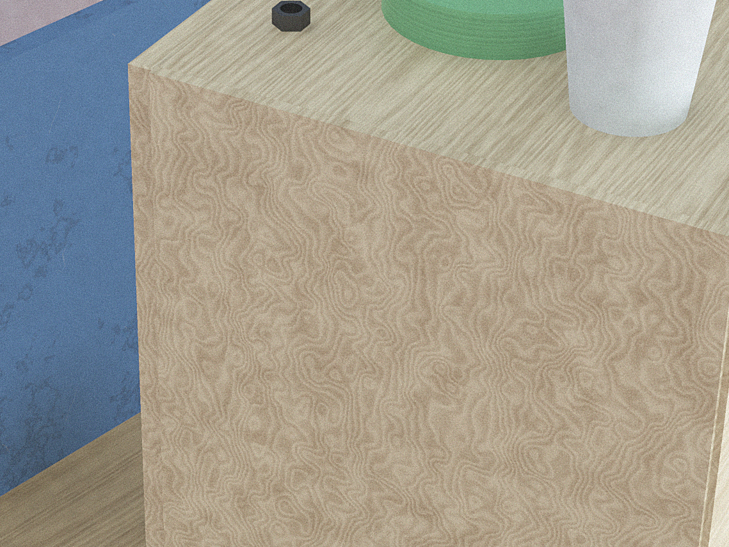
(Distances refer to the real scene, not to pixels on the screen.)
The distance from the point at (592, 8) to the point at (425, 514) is 271 mm.
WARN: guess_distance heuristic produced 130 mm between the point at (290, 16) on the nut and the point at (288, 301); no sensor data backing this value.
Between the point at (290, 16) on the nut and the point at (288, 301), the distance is 135 mm.
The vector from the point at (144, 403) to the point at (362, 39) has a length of 225 mm.
